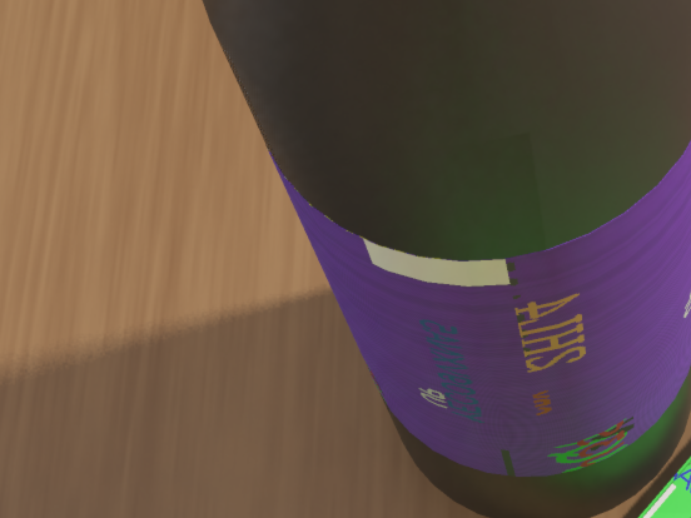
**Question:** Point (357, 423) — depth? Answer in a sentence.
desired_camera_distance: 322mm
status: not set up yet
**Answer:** The z-distance from the camera to point (357, 423) is 383mm.

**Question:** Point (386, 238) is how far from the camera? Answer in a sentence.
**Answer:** Along the camera's viewing axis, point (386, 238) is 230mm out.

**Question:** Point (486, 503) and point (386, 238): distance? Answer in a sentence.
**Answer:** Point (486, 503) and point (386, 238) are 141mm apart.

